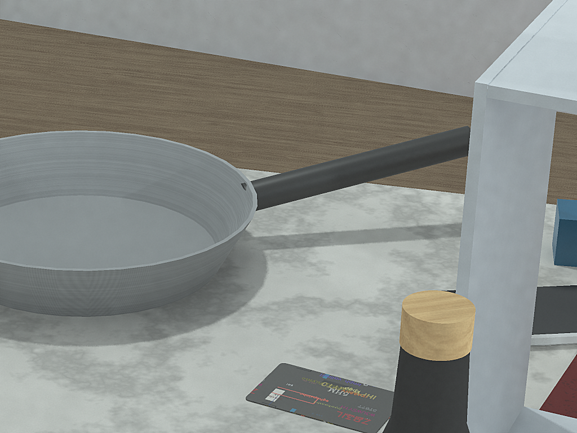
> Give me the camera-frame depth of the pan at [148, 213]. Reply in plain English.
The pan at [148, 213] has a depth from the camera of 141.9 cm.
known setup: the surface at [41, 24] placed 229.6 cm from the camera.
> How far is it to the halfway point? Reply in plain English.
Going by the figure you gave, it's 114.8 cm.
